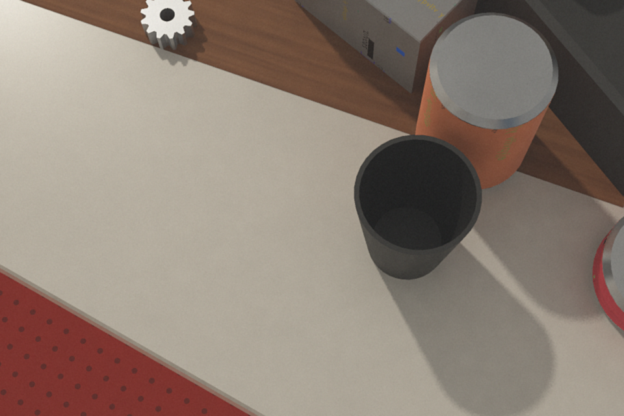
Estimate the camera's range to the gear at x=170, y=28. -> 72.1 cm.
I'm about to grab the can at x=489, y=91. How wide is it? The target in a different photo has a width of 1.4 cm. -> 7.1 cm.
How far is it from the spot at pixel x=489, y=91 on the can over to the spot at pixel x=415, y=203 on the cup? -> 11 cm.
